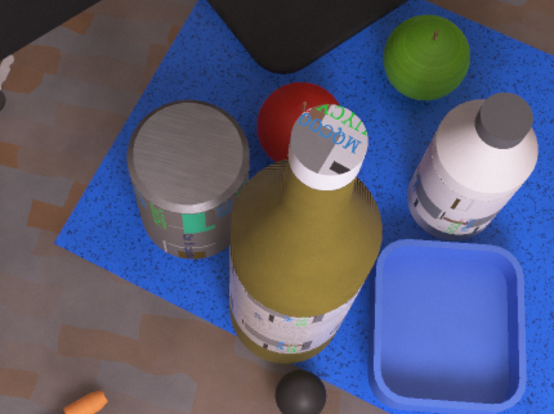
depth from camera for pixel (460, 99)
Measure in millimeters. Seen from the camera, pixel (460, 99) lies at a depth of 719 mm.
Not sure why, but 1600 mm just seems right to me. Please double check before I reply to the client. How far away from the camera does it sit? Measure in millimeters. The z-distance from the camera to pixel (460, 99) is 719 mm.
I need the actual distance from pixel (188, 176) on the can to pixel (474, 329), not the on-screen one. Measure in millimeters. Going straight from pixel (188, 176) on the can to pixel (474, 329) covers 229 mm.
